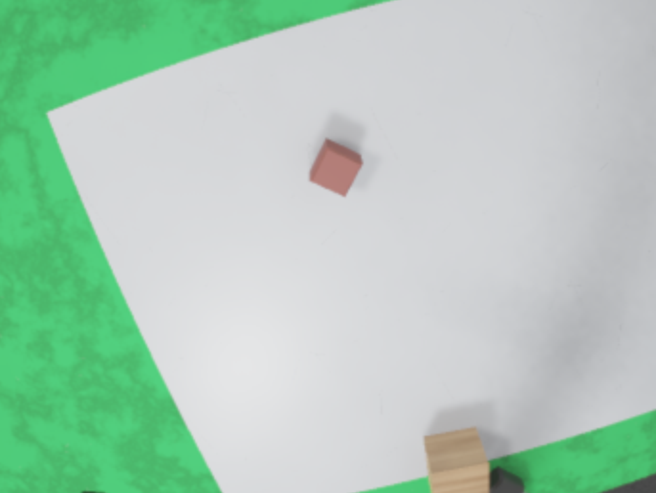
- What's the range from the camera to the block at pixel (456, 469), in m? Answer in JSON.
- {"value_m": 0.347}
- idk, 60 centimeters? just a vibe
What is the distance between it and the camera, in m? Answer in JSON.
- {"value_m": 0.347}
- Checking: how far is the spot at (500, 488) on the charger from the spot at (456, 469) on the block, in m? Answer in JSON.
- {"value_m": 0.057}
